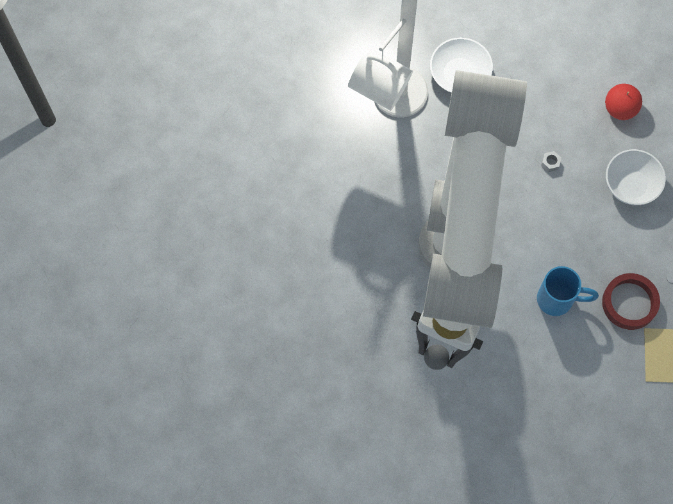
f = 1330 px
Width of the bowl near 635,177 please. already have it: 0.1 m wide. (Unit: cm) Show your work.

True span = 10.0 cm (from the question)
Answer: 10.0 cm
